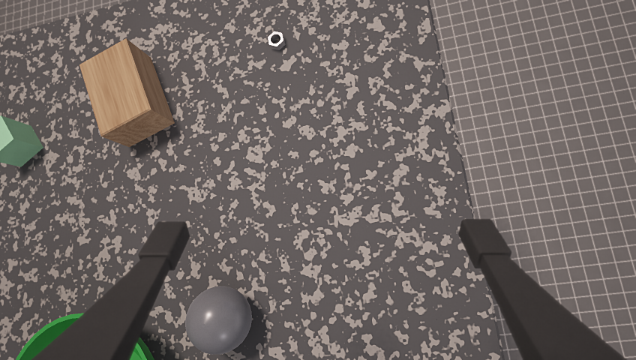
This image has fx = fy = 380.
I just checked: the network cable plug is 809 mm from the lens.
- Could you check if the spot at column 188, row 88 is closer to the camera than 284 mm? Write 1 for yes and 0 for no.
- 0
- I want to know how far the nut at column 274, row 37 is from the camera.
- Roughly 327 mm.
